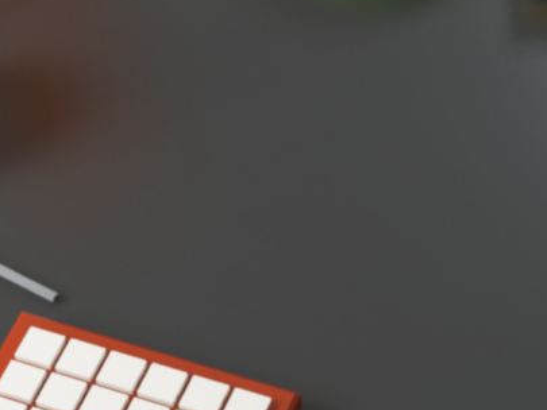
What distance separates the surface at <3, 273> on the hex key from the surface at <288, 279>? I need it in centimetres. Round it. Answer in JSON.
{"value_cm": 13}

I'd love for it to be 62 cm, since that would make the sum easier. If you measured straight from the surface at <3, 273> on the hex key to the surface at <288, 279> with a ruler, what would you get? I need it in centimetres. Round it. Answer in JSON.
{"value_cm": 13}

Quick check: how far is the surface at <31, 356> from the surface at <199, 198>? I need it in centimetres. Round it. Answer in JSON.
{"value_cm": 12}

